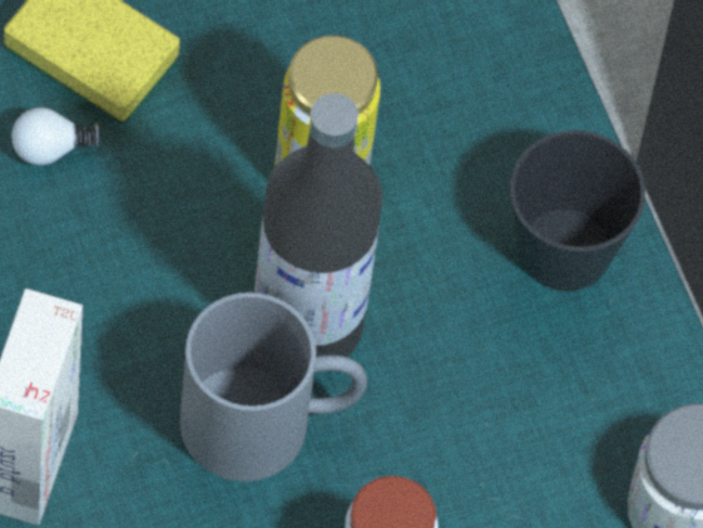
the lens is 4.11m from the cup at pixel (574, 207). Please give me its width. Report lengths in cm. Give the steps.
Depth = 411.0 cm (given)
Endpoints: (513, 210), (642, 210)
Size in pixels = 642 - 513 = 129 px
Focal length ≈ 5810 px
Actual size = depth × size in pixels / focal length = 411.0 × 129 / 5810 = 9.1 cm
